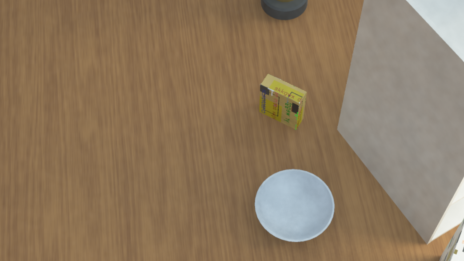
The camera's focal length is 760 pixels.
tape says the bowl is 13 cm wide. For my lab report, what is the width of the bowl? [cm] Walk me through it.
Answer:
Physical size ≈ 13.0 cm (from the question)
So the width is 13.0 cm.
